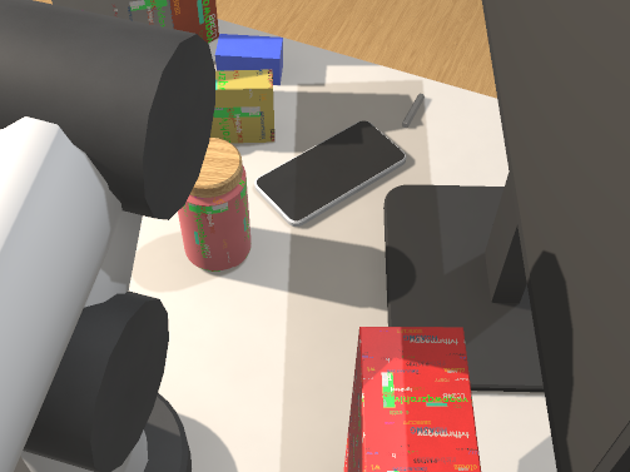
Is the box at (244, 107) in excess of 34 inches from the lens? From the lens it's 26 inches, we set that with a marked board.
nope
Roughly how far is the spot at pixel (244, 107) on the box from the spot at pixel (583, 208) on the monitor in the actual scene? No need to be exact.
14 inches
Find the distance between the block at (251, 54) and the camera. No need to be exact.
28 inches
